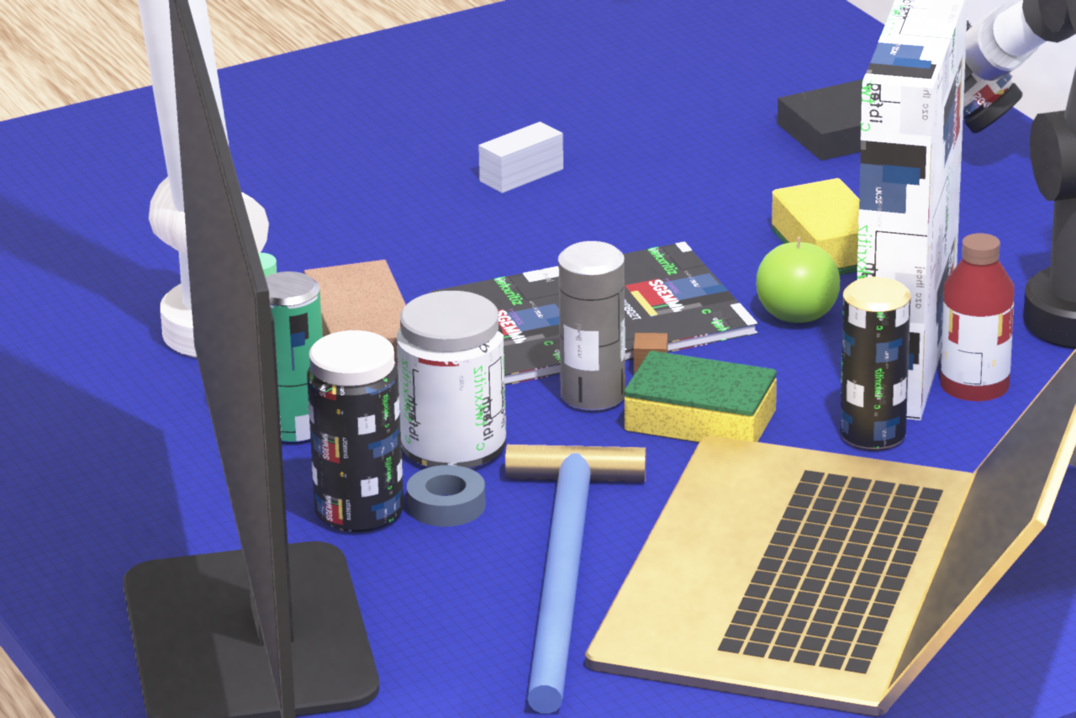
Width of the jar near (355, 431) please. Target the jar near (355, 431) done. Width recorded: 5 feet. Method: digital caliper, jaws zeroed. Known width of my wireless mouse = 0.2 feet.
About 0.2 feet, going by the photo. Is 5 feet a typo?
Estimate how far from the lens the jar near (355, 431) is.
9.3 feet
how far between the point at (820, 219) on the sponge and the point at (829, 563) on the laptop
1.7 feet
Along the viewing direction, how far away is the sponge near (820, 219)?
10.6 feet
